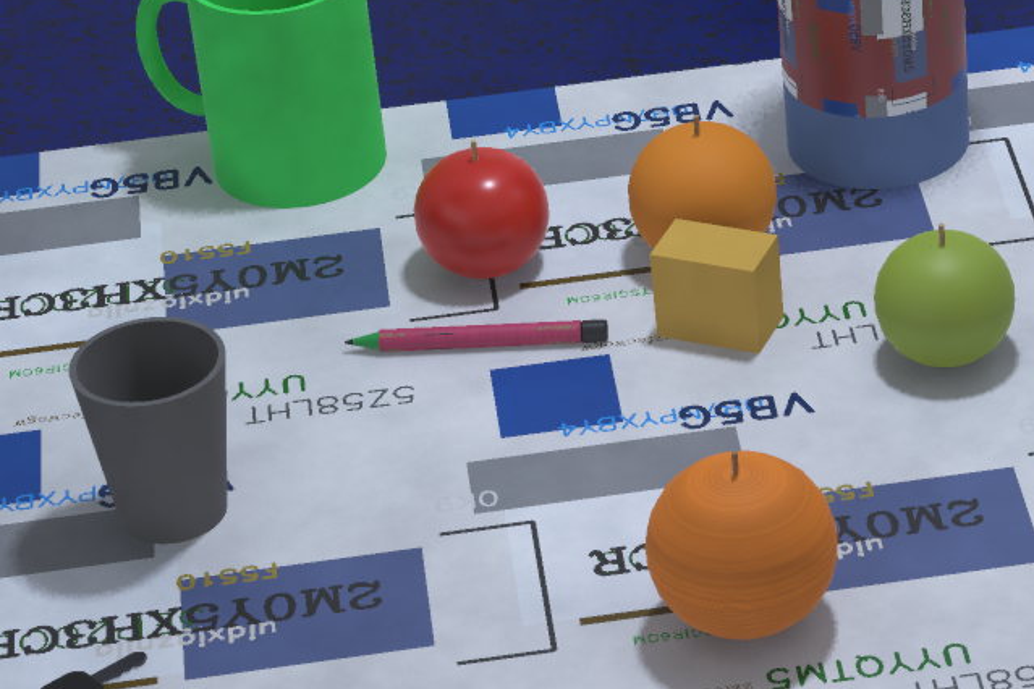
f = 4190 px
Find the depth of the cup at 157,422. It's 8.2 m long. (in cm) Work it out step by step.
8.2 m can't be right, so I'll go by the picture.
Actual span ≈ 9.5 cm
Edges: (147, 319), (147, 541)
Apparent span = 541 - 319 = 222 px
Depth = focal length · actual span / apparent span = 4190 · 9.5 / 222 = 179.3 cm
